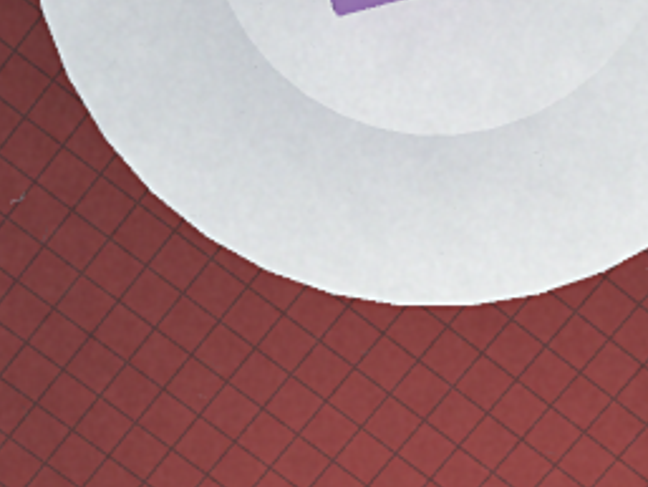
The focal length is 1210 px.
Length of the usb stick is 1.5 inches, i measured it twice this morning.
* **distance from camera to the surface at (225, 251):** 16.1 inches
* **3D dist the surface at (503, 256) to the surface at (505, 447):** 2.9 inches
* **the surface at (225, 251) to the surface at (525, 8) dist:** 5 inches
